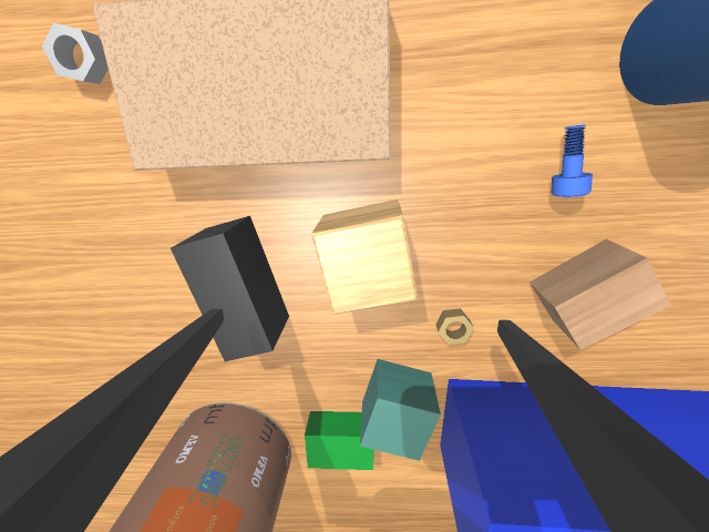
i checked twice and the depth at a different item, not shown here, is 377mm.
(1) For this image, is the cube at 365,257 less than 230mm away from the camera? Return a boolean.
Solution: True
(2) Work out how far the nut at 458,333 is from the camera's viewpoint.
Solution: Depth: 190mm.
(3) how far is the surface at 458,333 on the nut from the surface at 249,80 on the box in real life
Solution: Looks like 153mm.
